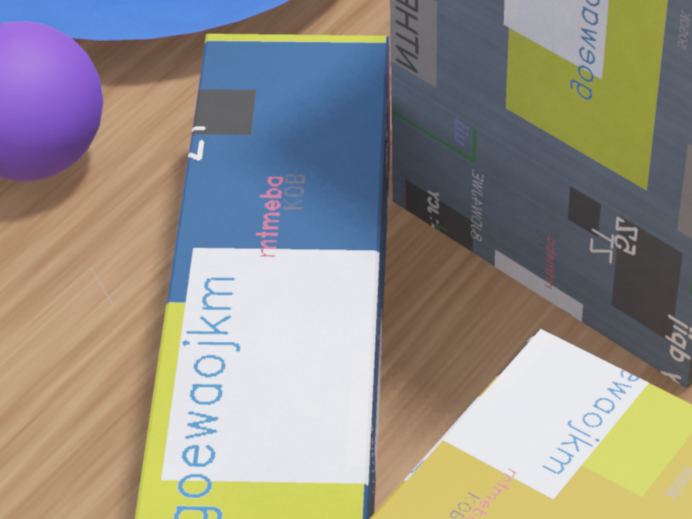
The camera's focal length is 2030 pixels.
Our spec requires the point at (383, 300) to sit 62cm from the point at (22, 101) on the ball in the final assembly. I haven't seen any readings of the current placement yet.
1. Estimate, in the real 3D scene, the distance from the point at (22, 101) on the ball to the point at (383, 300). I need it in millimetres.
110
